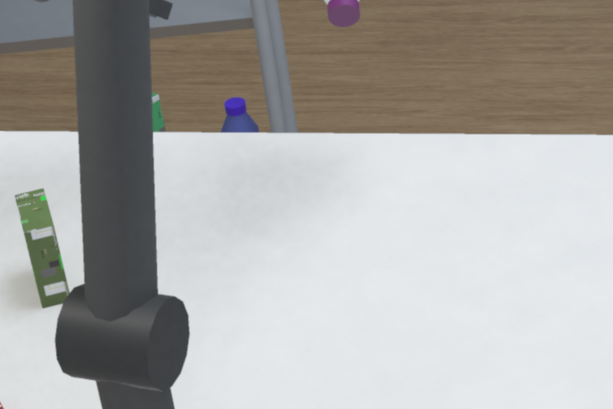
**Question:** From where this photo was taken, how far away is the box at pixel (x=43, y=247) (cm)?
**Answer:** 202

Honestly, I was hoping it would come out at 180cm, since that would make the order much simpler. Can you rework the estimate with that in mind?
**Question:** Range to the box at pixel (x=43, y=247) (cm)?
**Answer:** 202

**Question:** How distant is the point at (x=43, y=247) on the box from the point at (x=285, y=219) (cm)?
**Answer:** 25

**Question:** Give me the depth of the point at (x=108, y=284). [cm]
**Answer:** 166

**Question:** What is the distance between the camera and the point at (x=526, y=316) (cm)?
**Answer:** 195

